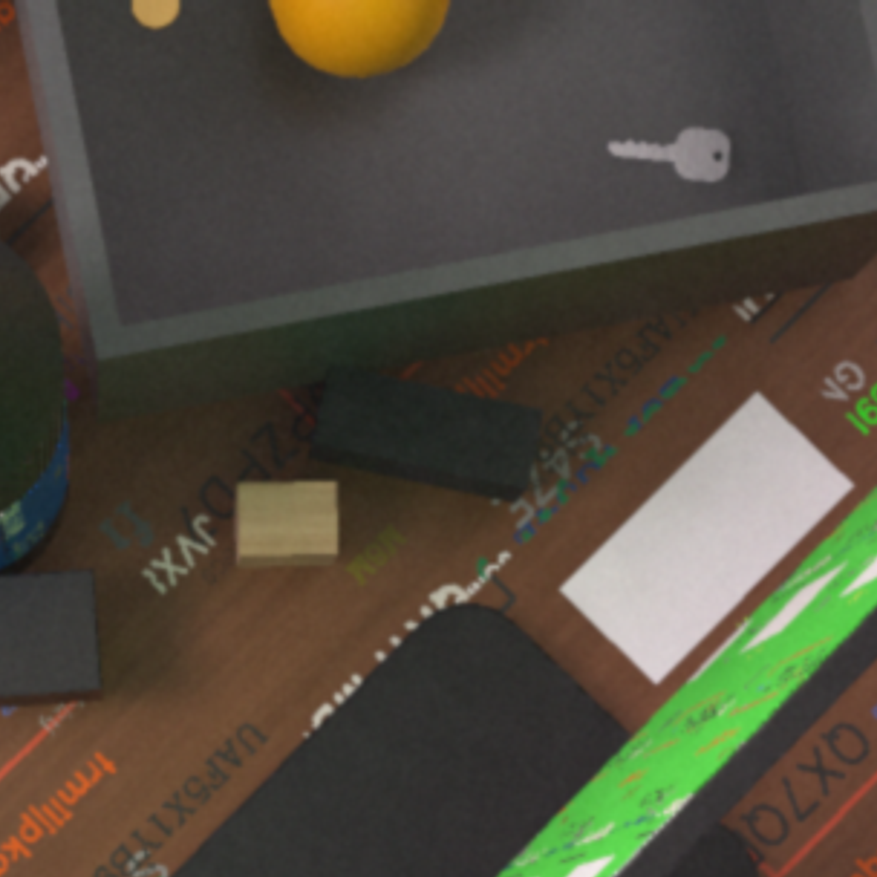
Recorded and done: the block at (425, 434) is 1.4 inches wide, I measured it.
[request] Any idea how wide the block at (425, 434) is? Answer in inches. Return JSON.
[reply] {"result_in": 1.4}
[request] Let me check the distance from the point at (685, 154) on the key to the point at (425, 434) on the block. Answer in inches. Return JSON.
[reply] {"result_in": 6.4}
